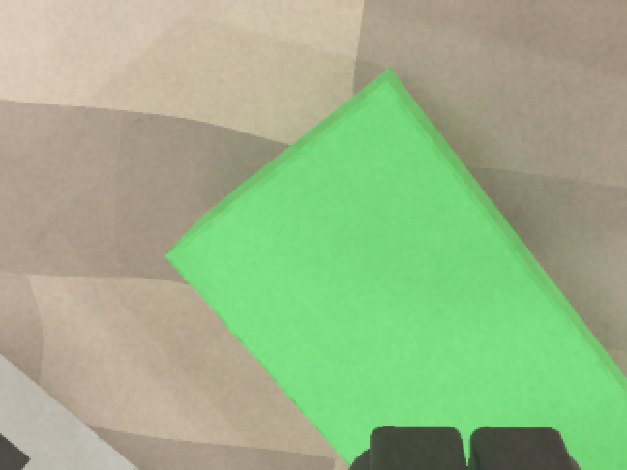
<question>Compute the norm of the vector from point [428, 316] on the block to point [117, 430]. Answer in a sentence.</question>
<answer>In the real scene, point [428, 316] on the block and point [117, 430] are separated by 7.9 centimeters, point to point.</answer>
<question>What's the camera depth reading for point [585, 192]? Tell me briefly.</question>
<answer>Along the camera's viewing axis, point [585, 192] is 15.5 centimeters out.</answer>
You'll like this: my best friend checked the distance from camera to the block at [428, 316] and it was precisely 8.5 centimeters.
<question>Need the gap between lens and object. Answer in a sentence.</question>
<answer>Along the camera's viewing axis, the block at [428, 316] is 8.5 centimeters out.</answer>
